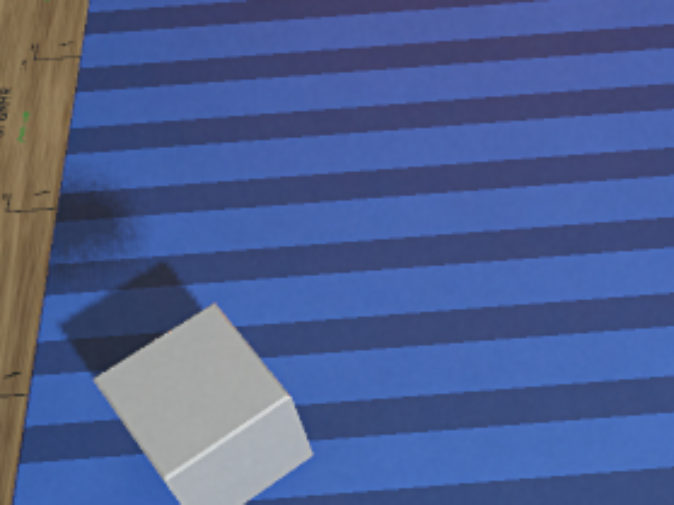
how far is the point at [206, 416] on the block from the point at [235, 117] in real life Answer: 18.9 cm
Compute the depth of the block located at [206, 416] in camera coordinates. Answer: 34.3 cm
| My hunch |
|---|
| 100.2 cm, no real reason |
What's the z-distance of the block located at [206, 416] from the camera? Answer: 34.3 cm
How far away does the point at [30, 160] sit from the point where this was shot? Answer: 140.3 cm
